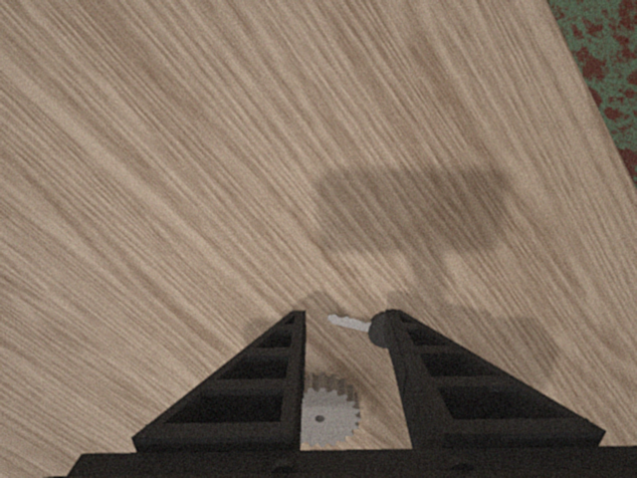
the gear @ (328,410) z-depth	17 cm
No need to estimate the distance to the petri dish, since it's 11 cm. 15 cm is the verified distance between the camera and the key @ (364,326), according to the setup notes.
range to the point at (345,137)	12 cm
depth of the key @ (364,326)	15 cm
